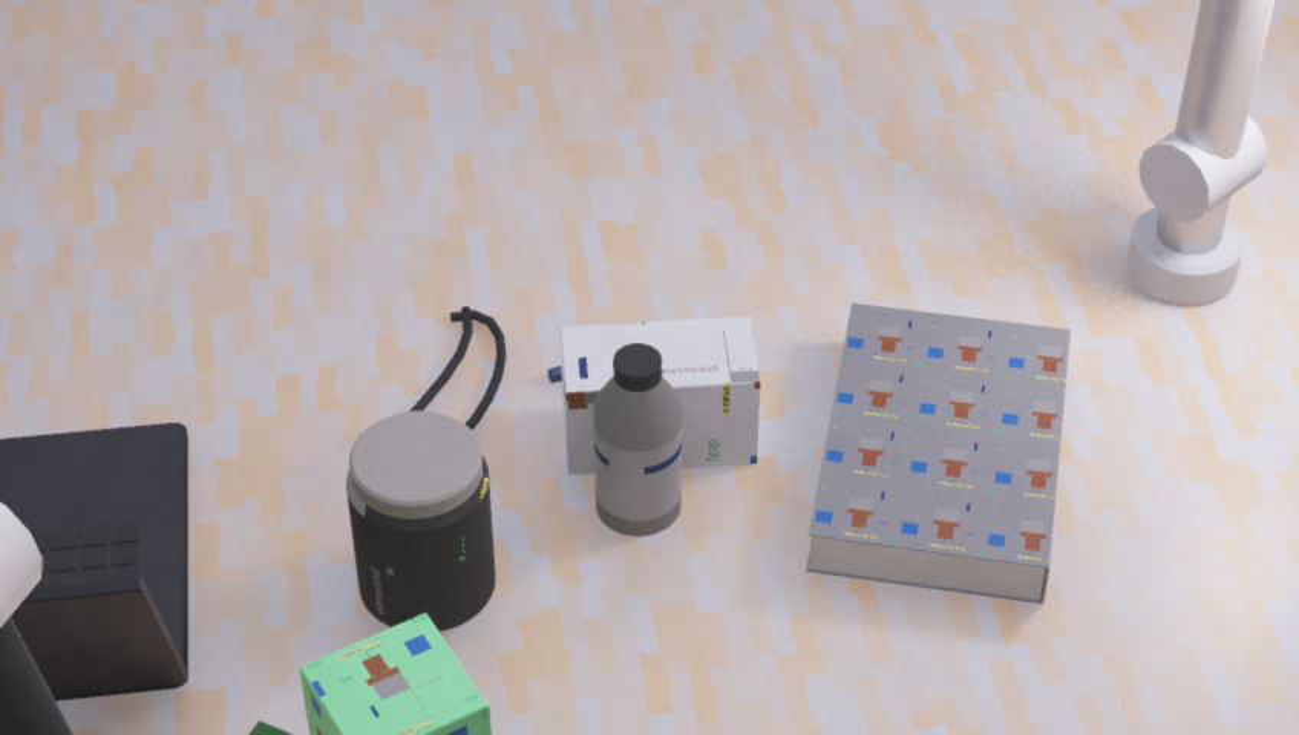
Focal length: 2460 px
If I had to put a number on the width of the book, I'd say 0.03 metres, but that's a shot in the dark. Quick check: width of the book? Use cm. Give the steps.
Depth ≈ 157.8 cm
Endpoints: (828, 438), (1058, 466)
Apparent size = √((1058 - 828)² + (466 - 438)²) = 232 px
Physical size = depth × apparent size / focal length = 157.8 × 232 / 2460 = 14.9 cm
